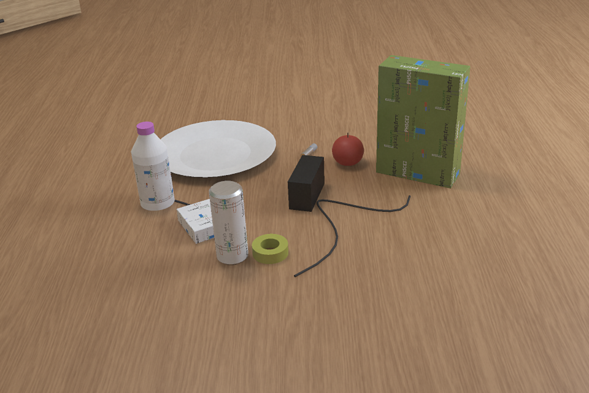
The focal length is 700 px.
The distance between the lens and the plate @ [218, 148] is 59.3 inches.
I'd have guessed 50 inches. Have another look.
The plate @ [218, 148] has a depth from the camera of 59.3 inches.
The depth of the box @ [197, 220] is 48.3 inches.
